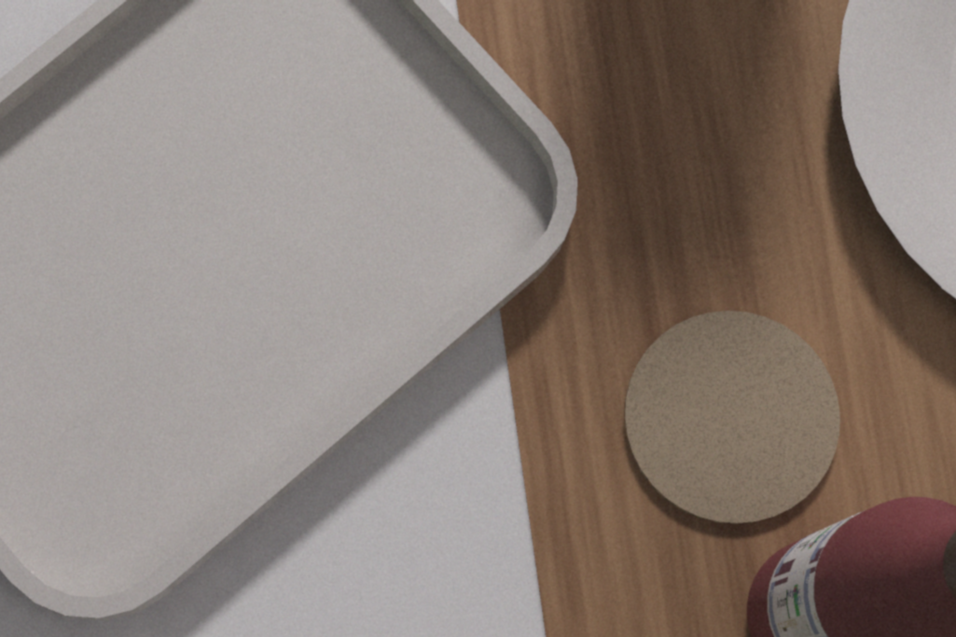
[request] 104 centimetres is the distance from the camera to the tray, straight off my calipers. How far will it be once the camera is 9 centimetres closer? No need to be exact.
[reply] 95 centimetres
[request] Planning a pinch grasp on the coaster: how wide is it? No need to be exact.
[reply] Approximately 11 centimetres
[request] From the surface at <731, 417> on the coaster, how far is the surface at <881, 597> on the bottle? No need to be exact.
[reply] Approximately 23 centimetres
